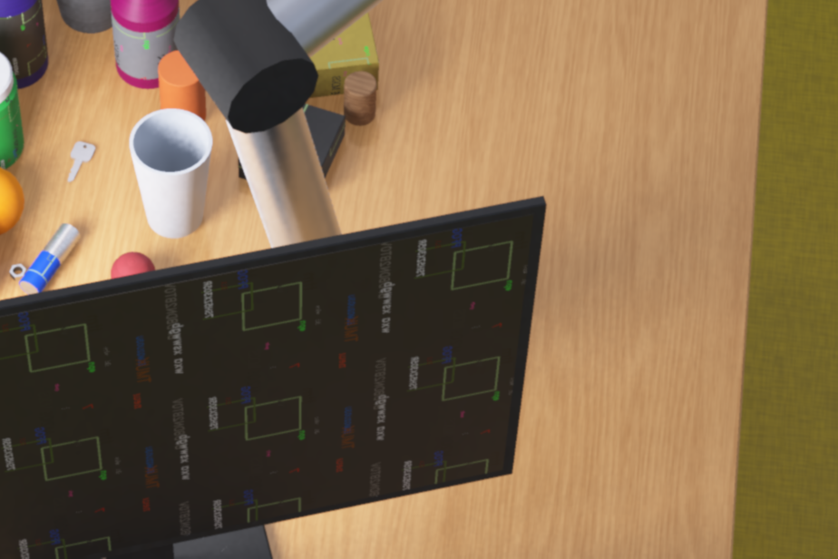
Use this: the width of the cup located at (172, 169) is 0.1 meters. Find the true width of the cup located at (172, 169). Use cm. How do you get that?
Physical size ≈ 10.0 cm, as given
There's nothing to calculate: the width is 10.0 cm.
